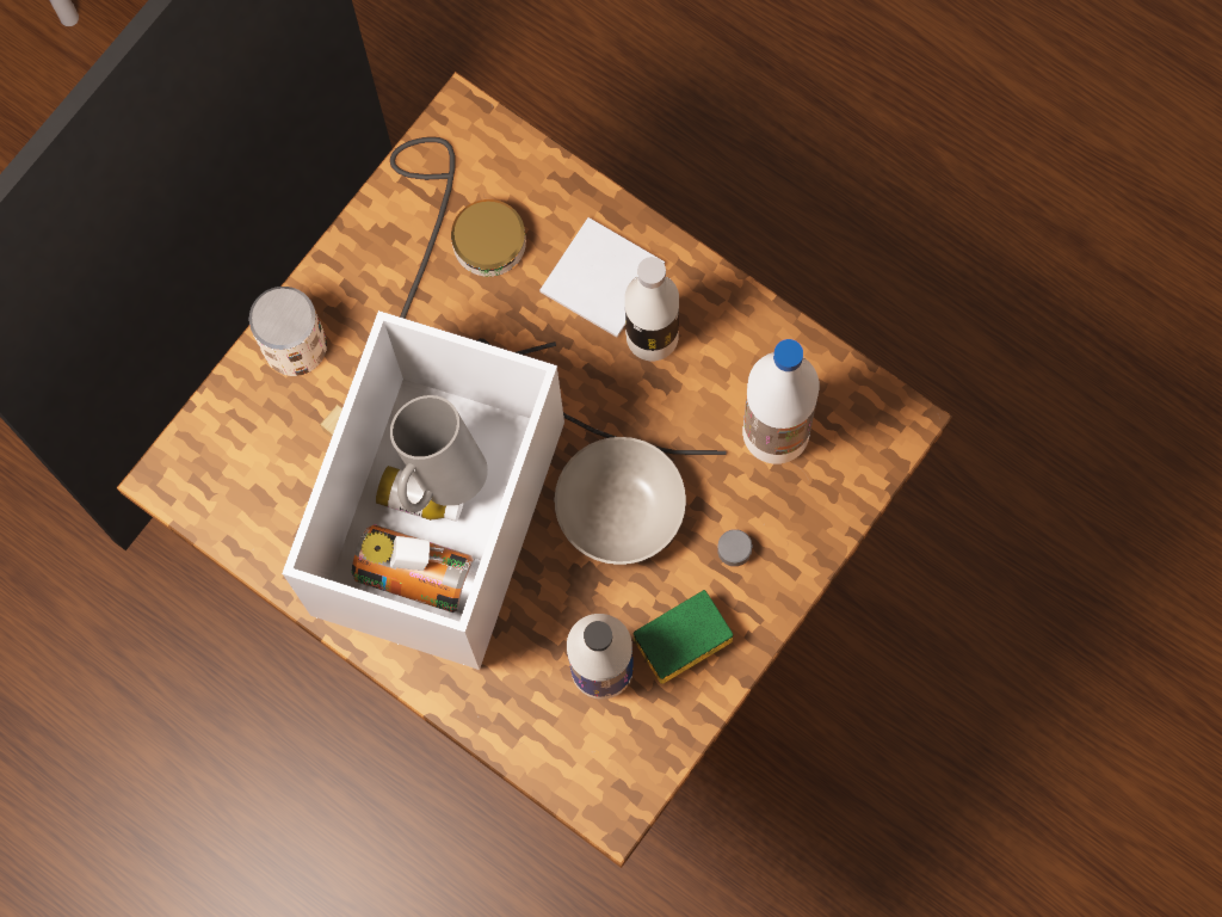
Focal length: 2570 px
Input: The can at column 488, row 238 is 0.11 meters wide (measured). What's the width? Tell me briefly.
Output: According to the information above, 0.11 meters.
